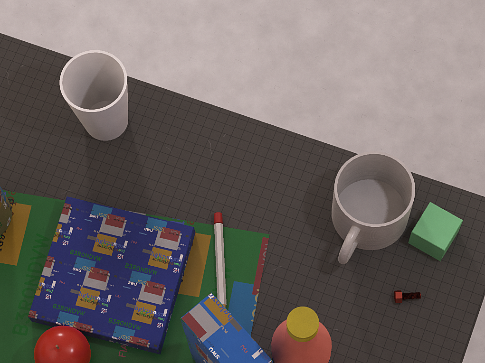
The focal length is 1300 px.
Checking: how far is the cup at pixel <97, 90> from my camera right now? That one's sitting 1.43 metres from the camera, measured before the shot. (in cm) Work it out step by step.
Distance from the camera = 143.0 cm (as stated)
There's nothing to calculate: the depth is 143.0 cm.
